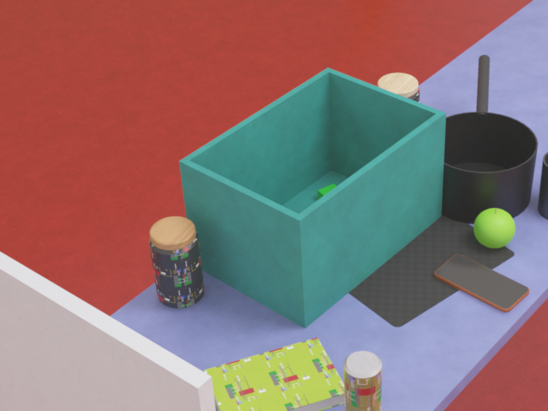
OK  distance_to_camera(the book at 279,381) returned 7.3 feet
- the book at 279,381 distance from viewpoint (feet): 7.3
